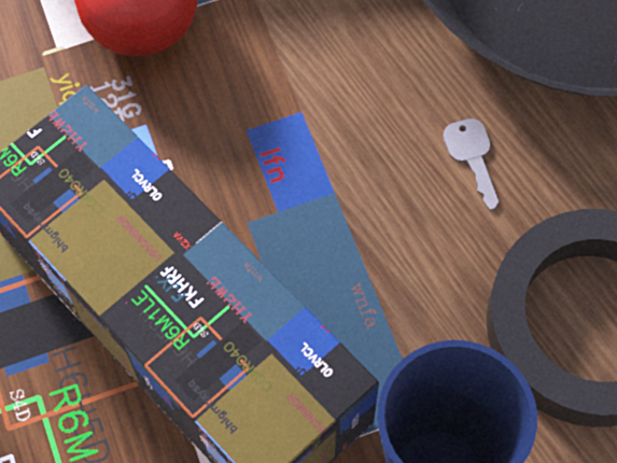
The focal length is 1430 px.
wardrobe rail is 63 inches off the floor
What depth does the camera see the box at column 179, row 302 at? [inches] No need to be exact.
26 inches
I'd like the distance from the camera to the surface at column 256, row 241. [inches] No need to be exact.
30 inches
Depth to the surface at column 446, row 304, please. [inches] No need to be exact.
29 inches
